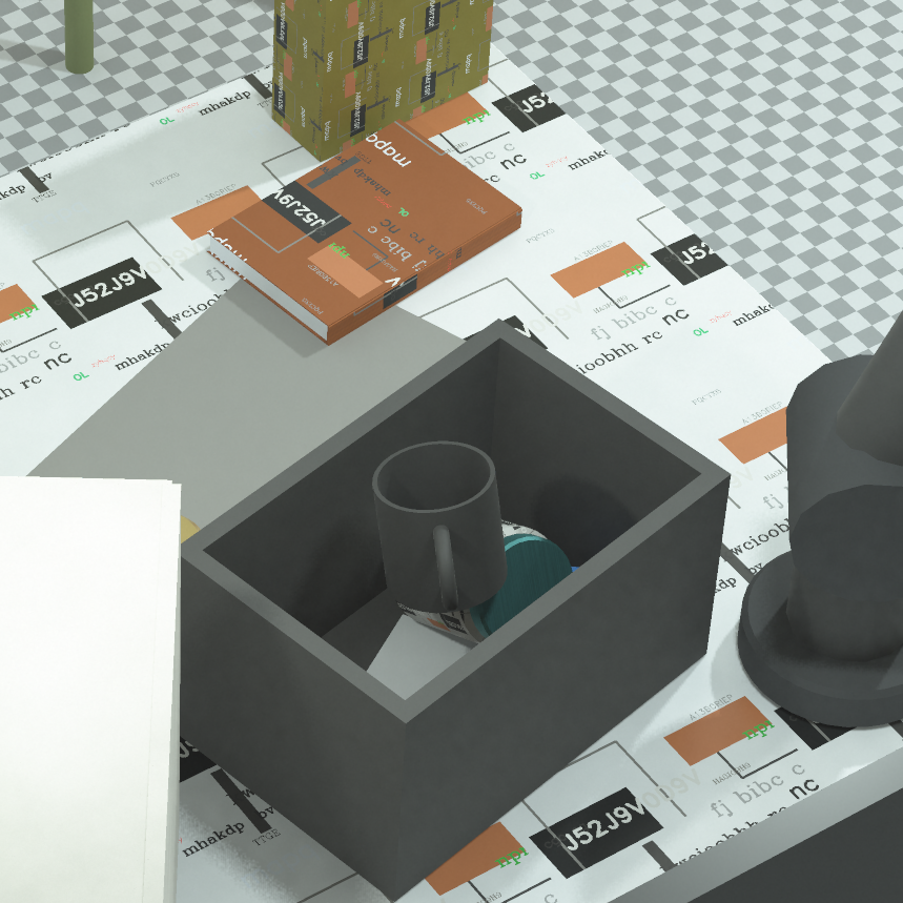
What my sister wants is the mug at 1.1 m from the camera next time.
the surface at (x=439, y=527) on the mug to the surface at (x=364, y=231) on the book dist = 0.5 m
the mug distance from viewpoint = 2.7 m
